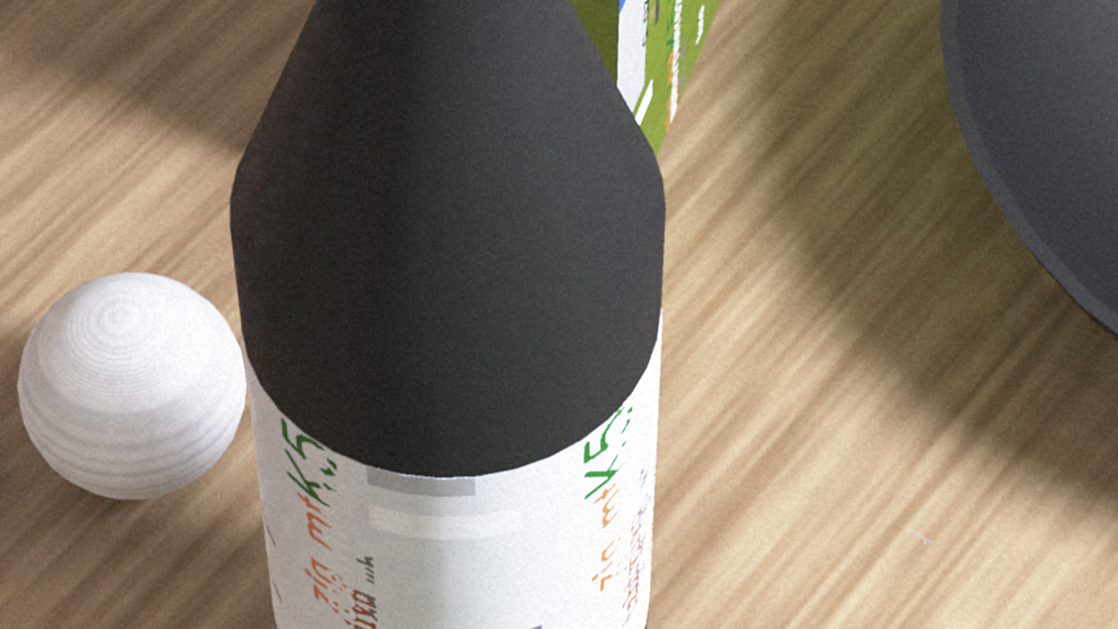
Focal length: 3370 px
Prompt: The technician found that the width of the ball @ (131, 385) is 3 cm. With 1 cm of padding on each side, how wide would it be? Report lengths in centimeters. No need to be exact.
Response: 5 cm

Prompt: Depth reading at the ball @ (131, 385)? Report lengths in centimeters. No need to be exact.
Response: 44 cm

